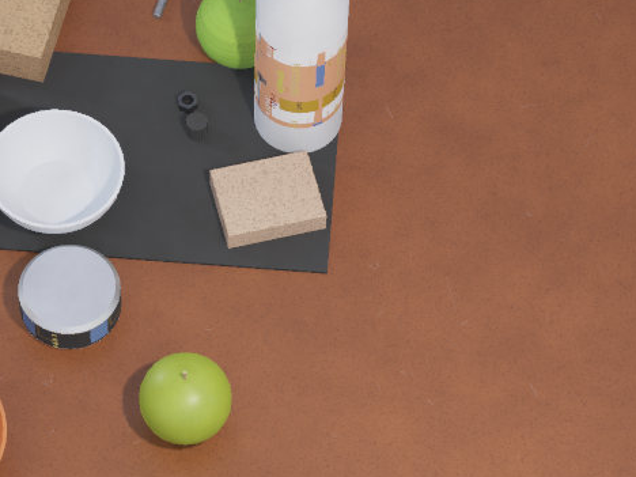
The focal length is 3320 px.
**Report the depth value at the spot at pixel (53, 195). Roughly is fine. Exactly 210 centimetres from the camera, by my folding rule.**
210 centimetres.

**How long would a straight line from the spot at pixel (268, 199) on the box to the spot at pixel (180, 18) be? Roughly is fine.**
16 centimetres.

